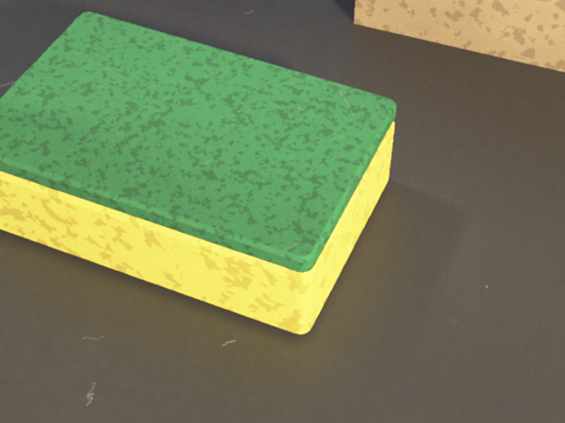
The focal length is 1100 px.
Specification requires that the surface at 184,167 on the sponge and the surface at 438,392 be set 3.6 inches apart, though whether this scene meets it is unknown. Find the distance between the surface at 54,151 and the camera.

The surface at 54,151 is at a depth of 11.6 inches.

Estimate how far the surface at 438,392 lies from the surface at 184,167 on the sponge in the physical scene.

The vector from the surface at 184,167 on the sponge to the surface at 438,392 has a length of 3.5 inches.

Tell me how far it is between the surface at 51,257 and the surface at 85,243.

Taking depth into account, the surface at 51,257 and the surface at 85,243 are 0.6 inches apart.

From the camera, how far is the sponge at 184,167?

In camera coordinates, the sponge at 184,167 has a depth of 11.5 inches.

